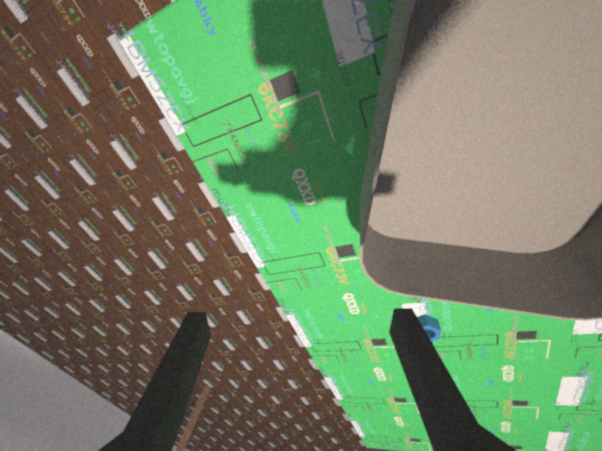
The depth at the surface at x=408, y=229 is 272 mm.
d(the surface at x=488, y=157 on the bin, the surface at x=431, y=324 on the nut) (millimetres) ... 213
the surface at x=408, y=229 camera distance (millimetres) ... 272
